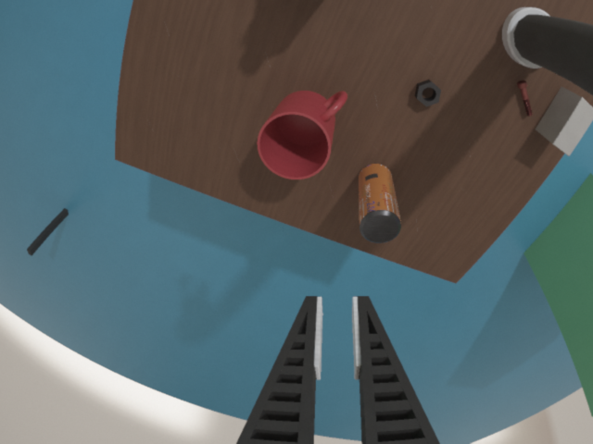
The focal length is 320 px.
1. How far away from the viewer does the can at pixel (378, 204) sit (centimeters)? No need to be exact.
38 centimeters
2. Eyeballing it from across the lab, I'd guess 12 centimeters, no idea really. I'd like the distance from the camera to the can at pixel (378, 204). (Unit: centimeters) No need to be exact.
38 centimeters
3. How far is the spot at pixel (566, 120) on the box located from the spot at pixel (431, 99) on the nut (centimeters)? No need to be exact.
21 centimeters
